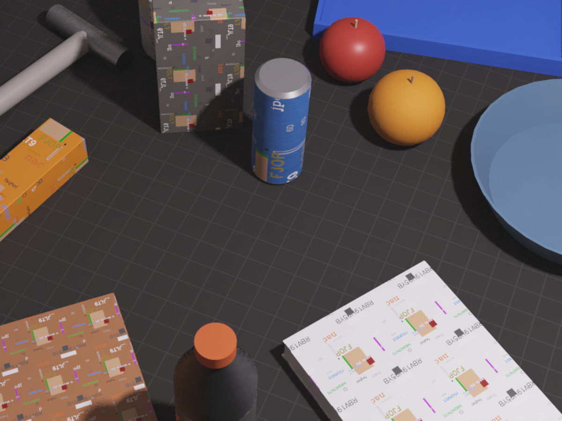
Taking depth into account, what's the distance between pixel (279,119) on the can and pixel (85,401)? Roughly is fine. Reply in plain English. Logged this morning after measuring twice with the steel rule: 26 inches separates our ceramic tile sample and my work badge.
Between pixel (279,119) on the can and pixel (85,401), the distance is 12 inches.
